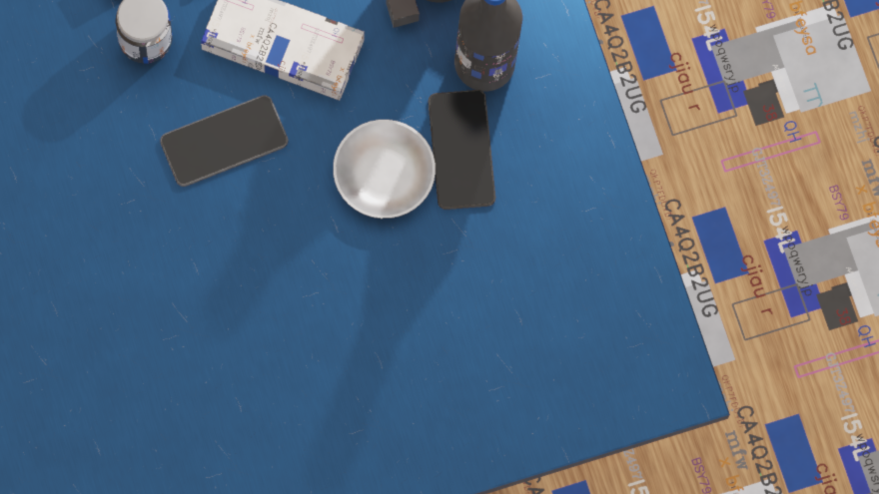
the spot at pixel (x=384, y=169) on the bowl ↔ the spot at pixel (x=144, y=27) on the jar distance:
0.35 m
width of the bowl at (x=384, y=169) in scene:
0.12 m
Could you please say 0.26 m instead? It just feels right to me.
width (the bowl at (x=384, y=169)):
0.12 m
